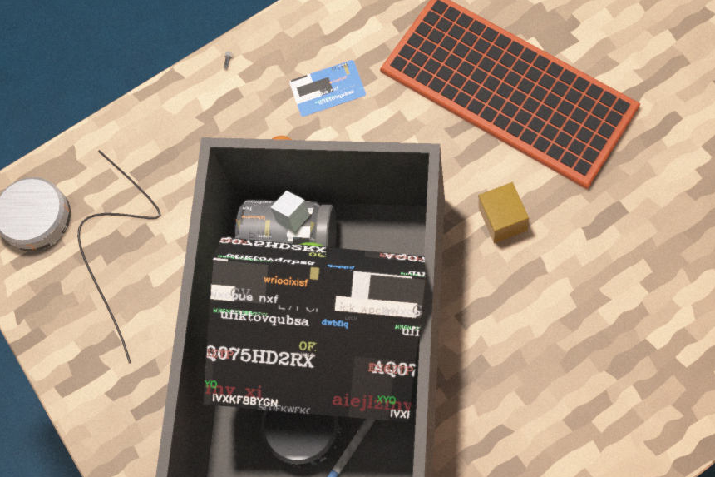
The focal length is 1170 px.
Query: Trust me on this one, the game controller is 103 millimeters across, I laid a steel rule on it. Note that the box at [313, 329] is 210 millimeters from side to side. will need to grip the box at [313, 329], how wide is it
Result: 210 millimeters
